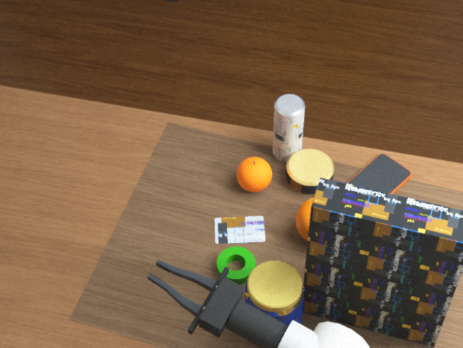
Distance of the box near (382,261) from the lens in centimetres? 117.4
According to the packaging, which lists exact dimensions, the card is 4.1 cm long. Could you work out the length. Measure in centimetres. 4.1
